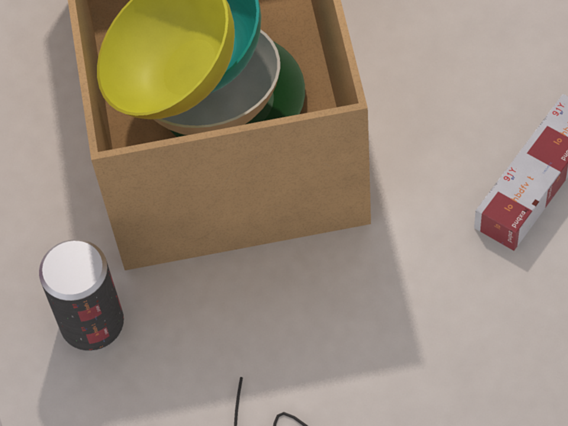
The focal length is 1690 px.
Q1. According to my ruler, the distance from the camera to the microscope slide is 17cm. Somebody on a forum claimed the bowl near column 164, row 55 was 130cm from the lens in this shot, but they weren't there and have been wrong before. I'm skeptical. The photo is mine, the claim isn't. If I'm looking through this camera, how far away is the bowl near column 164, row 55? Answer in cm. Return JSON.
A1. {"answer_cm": 171}

